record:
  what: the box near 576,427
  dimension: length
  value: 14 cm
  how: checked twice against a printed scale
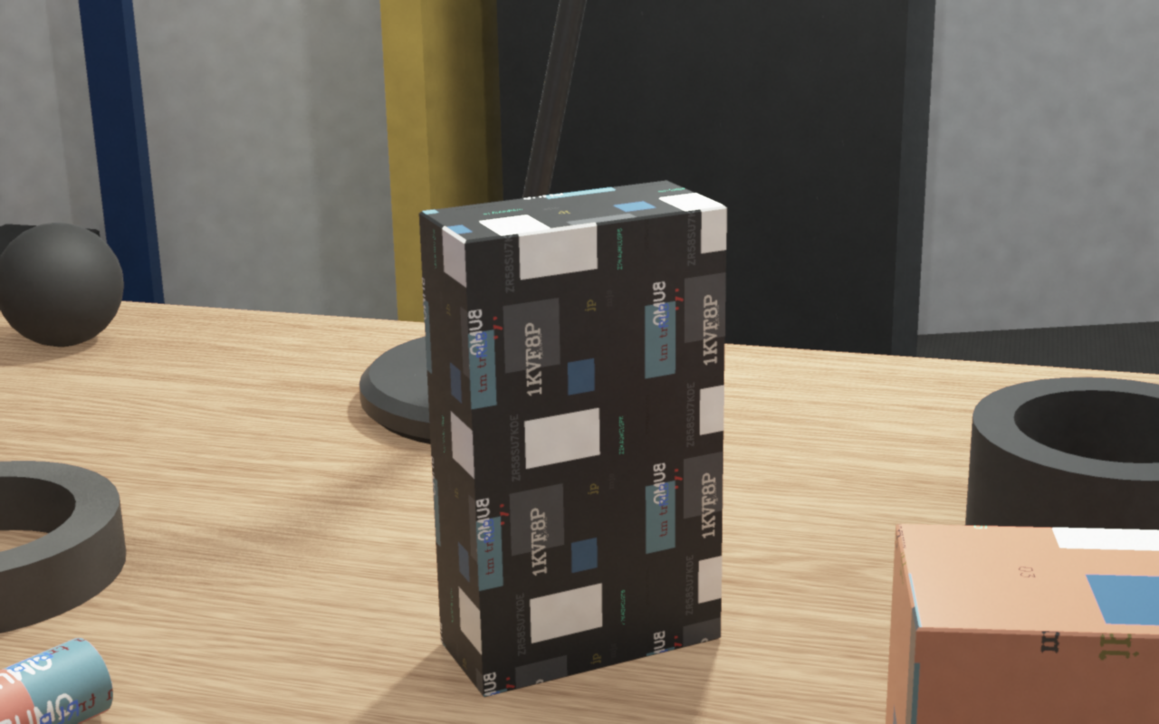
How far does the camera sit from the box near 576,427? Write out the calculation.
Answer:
Physical size ≈ 14.0 cm (from the question)
Edges: (571, 193), (596, 669)
Apparent size = sqrt((596 - 571)^2 + (669 - 193)^2) = 477 px
Focal length ≈ 1650 px
Distance = focal length * physical size / apparent size = 1650 * 14.0 / 477 = 48.4 cm
